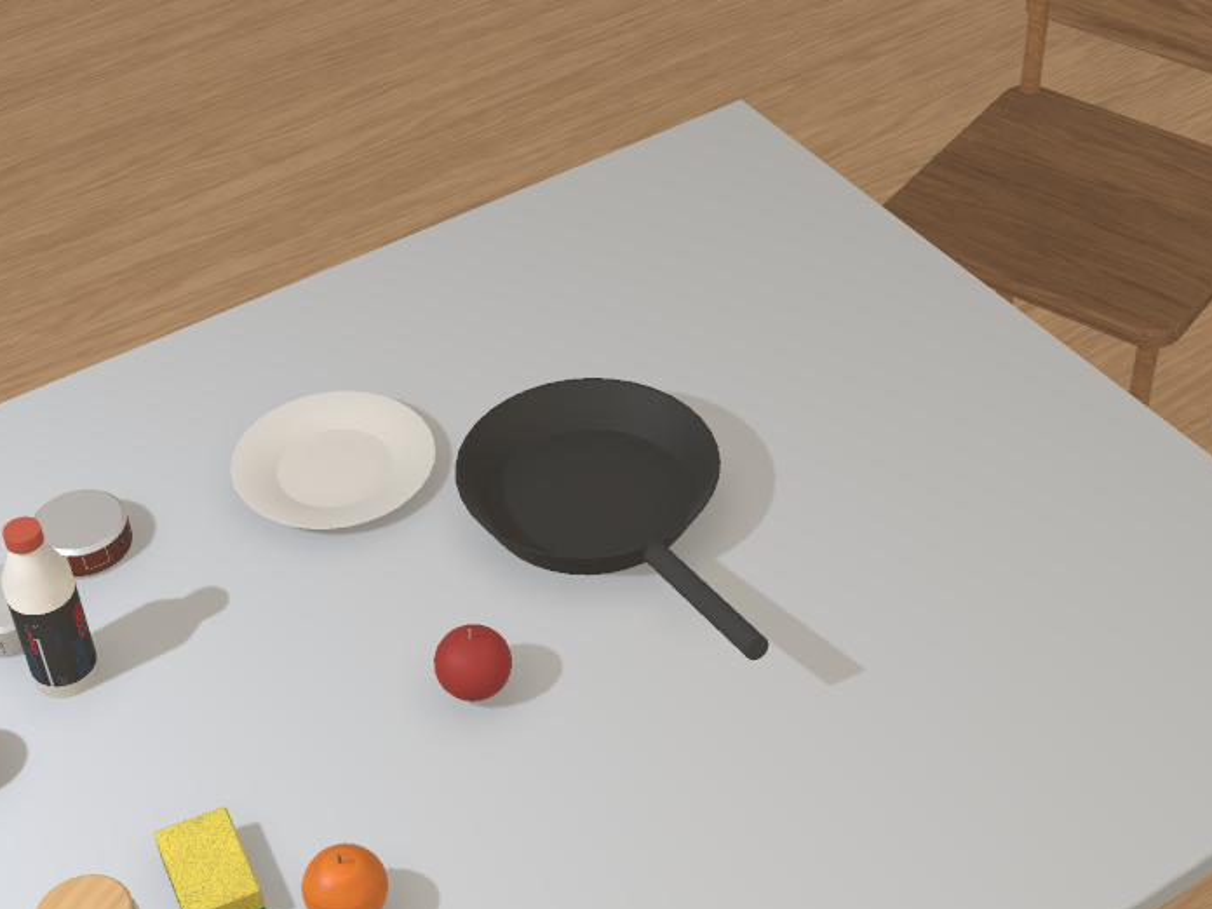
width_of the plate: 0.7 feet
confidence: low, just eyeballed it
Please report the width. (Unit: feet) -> 0.6
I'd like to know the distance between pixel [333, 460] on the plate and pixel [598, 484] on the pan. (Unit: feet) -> 0.8
